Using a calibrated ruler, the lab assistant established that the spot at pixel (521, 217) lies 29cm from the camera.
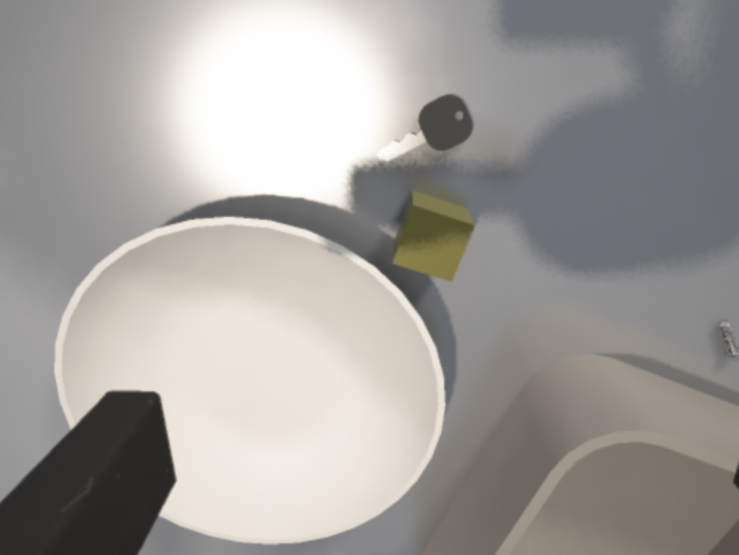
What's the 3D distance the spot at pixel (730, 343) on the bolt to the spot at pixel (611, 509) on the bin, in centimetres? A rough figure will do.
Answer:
~15cm
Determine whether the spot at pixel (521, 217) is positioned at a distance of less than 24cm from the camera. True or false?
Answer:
false
